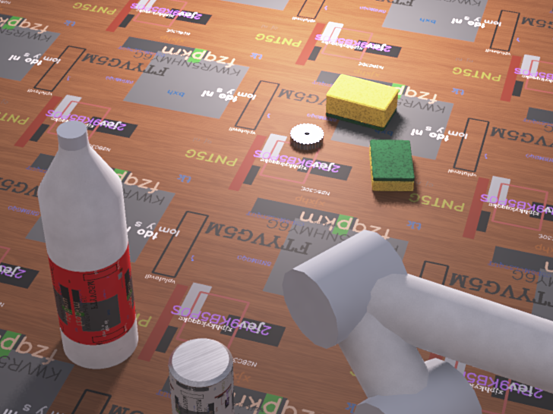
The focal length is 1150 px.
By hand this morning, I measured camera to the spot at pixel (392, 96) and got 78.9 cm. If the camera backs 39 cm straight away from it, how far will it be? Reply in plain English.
It works out to 117.9 cm.
